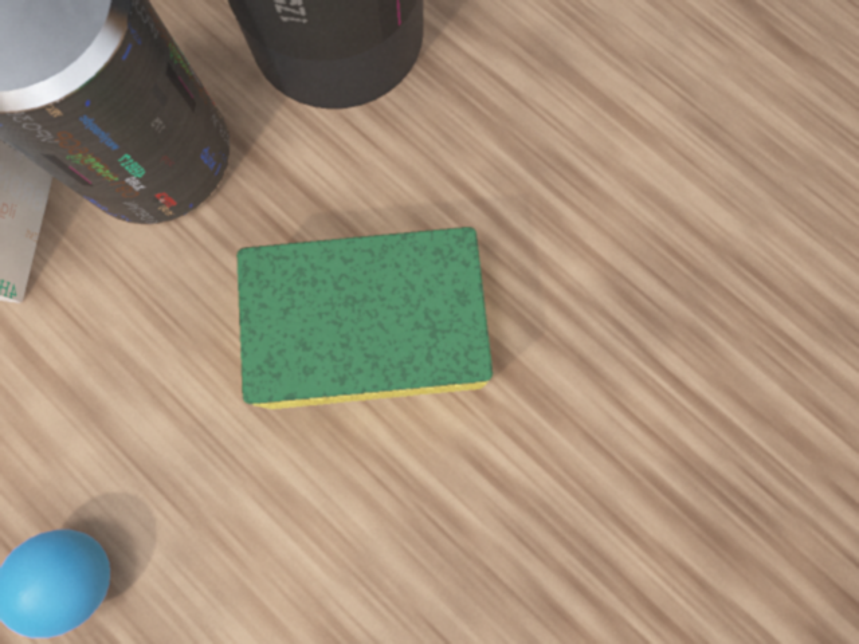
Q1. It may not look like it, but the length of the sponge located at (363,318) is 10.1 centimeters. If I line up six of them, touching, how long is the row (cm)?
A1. That would be 60.6 cm.

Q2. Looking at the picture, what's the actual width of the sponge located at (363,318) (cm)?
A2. 6.8 cm

